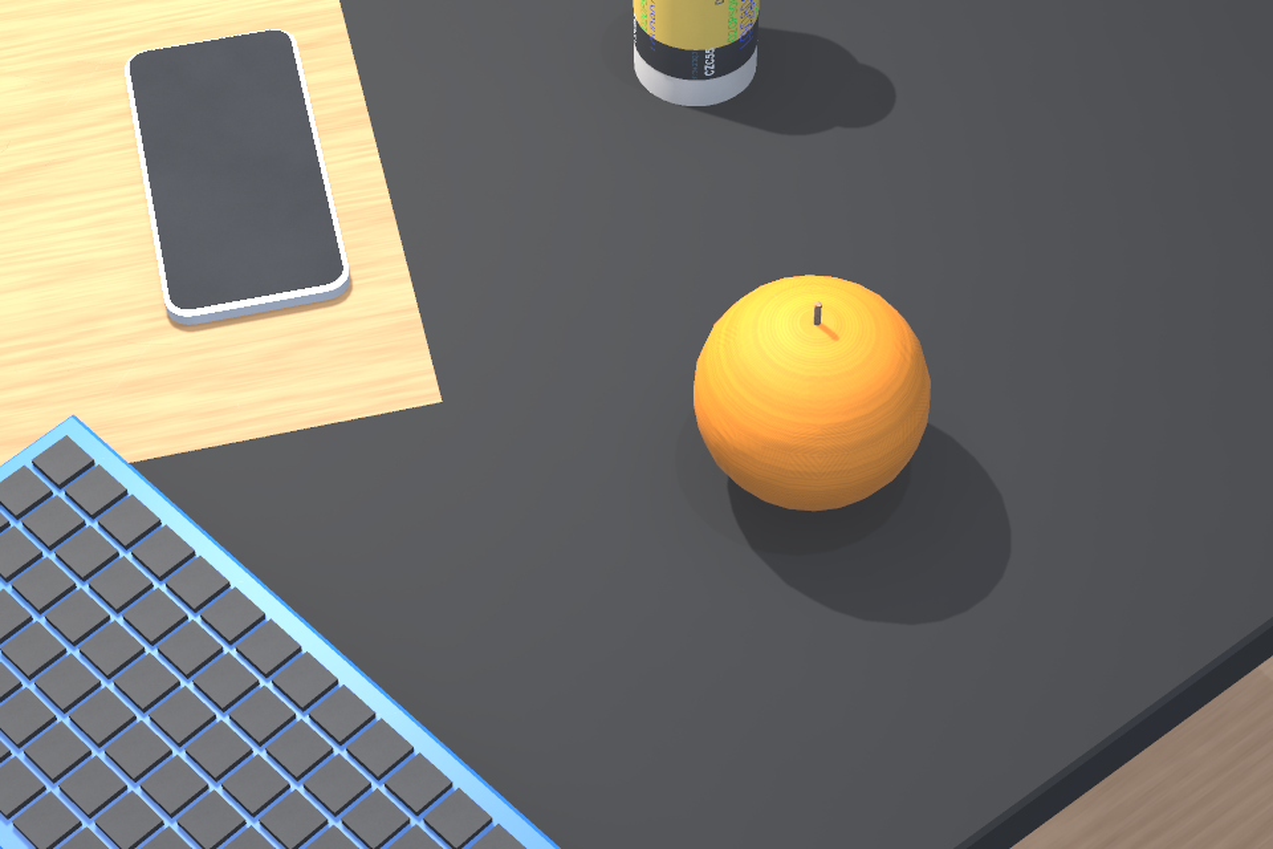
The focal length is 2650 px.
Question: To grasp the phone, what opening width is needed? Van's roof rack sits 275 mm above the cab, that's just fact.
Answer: 71 mm

